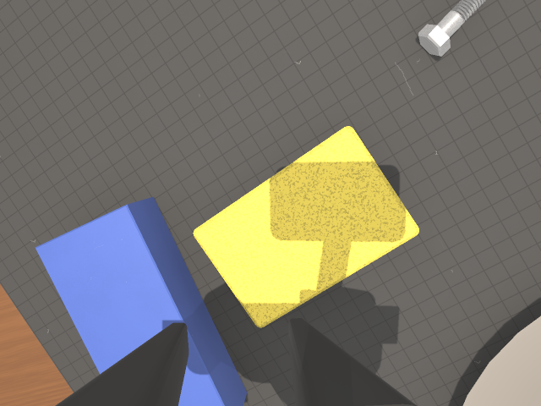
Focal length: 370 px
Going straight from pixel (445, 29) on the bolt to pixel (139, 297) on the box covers 22.4cm.
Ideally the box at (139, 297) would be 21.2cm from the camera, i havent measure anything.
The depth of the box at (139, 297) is 21.6cm.
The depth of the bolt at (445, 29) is 19.8cm.
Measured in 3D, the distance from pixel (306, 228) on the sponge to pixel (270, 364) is 10.4cm.
